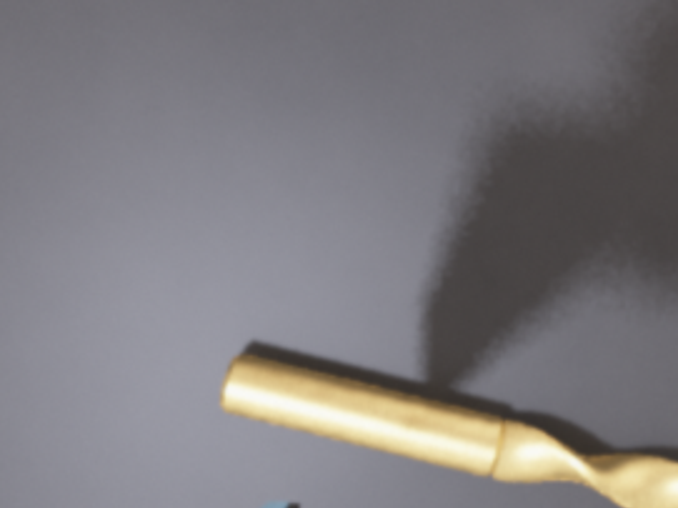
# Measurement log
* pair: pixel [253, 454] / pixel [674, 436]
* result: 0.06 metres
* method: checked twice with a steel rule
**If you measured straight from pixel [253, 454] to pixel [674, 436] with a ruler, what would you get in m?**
0.06 metres.

